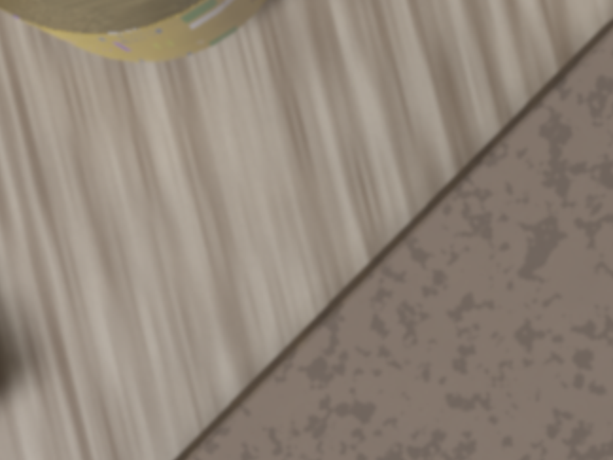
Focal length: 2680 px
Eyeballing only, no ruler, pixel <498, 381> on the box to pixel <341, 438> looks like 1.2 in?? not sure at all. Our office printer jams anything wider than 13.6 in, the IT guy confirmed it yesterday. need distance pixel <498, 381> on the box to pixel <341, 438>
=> approx 1.3 in
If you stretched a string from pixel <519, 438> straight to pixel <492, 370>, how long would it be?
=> Looks like 0.6 in.
